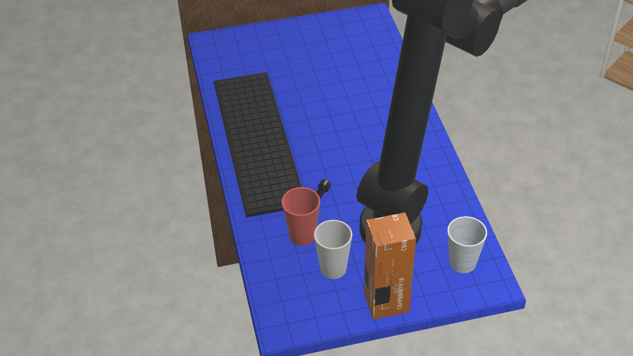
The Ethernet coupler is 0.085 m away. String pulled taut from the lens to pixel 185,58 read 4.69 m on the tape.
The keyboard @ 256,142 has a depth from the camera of 2.62 m.
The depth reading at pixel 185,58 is 4.69 m.
